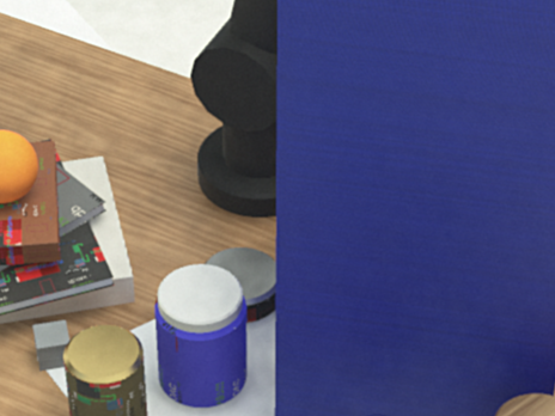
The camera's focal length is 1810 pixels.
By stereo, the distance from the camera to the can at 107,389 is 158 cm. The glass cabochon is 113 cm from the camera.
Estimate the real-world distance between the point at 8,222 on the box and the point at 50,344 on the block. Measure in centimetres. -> around 13 cm
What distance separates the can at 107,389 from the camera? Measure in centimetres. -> 158 cm
